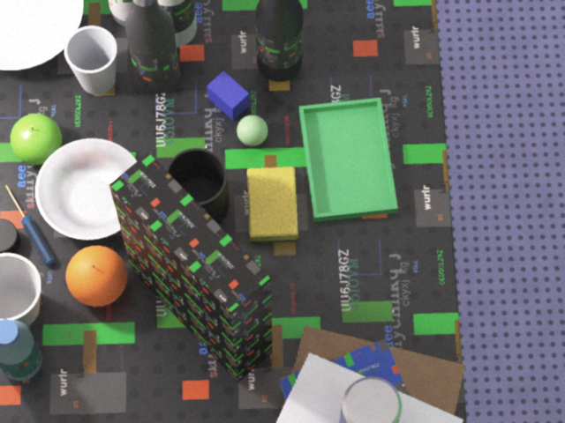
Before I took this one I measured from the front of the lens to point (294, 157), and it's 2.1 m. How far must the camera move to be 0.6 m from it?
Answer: 1.5 m
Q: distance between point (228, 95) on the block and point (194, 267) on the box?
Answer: 0.41 m
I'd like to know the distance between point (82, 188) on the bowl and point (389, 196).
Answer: 0.4 m
